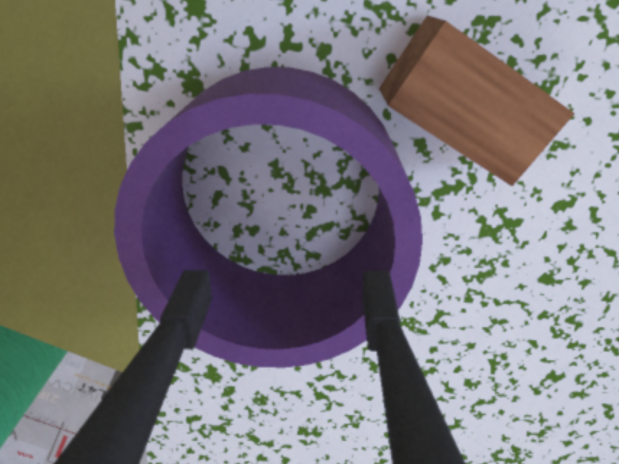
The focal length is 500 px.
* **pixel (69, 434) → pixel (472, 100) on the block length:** 1243 mm
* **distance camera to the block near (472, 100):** 148 mm
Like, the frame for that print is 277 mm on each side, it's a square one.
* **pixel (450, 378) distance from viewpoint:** 232 mm
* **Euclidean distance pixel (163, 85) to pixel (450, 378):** 177 mm
